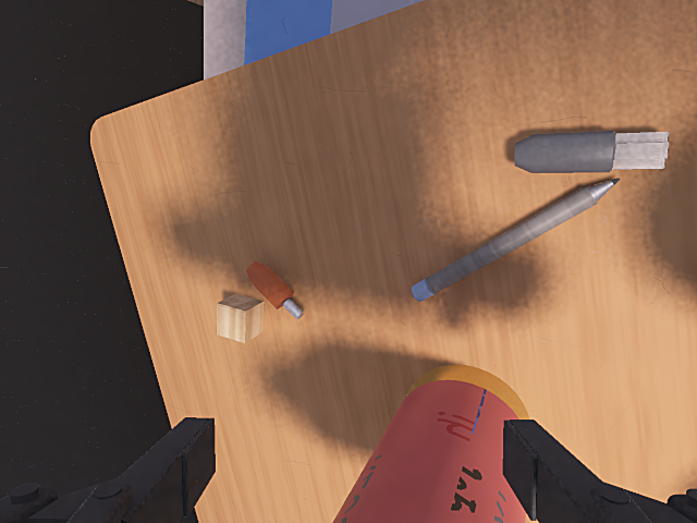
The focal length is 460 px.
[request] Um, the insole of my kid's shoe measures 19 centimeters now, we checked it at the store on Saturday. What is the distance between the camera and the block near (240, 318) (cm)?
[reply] 22.6 centimeters.
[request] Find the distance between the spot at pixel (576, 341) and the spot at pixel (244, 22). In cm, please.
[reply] 19.7 centimeters.
